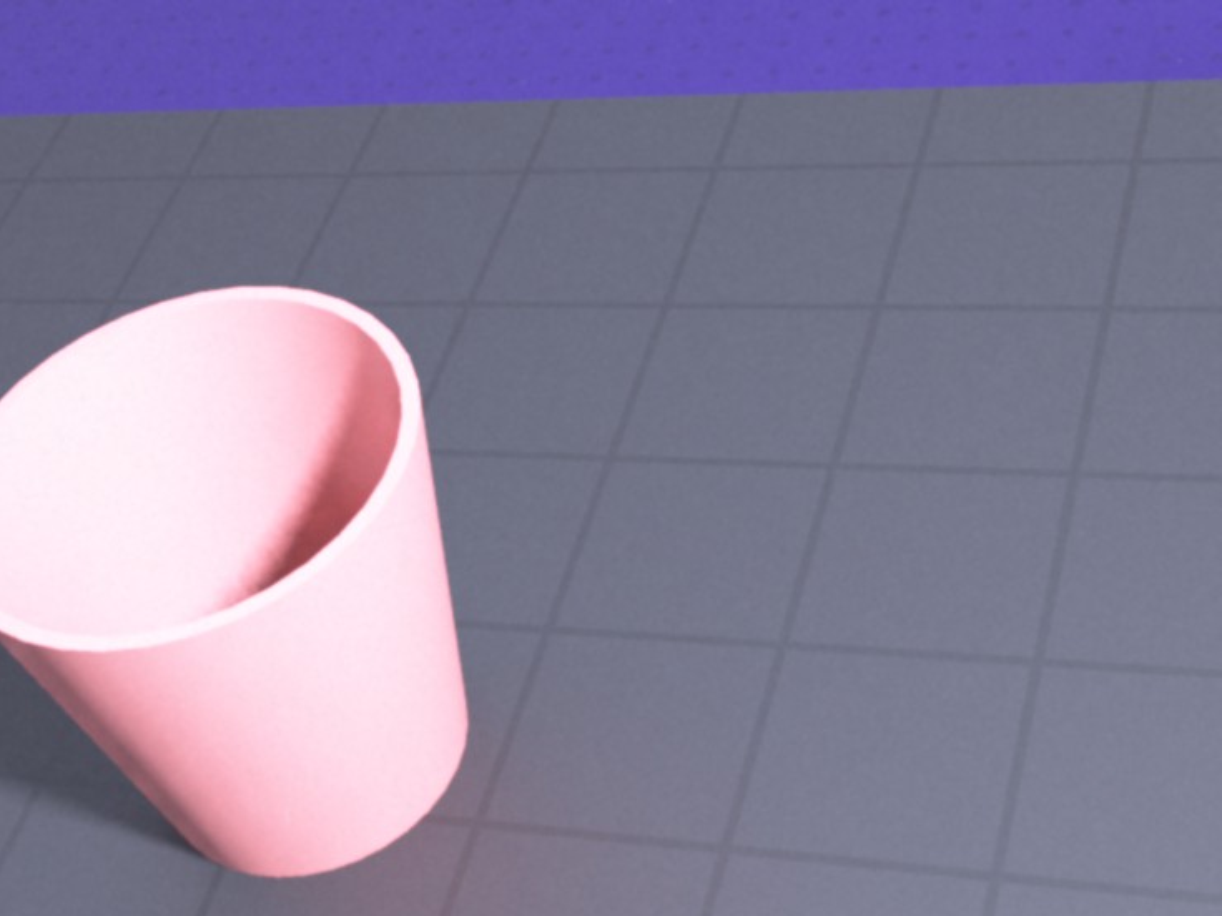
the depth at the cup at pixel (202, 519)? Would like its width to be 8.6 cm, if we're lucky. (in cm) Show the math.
Actual span ≈ 10.9 cm
Edges: (66, 350), (457, 764)
Span in the image = √((457 − 66)² + (764 − 350)²) = 569 px
Focal length ≈ 2390 px
Distance = focal length × actual span ÷ span in the image = 2390 × 10.9 ÷ 569 = 45.8 cm
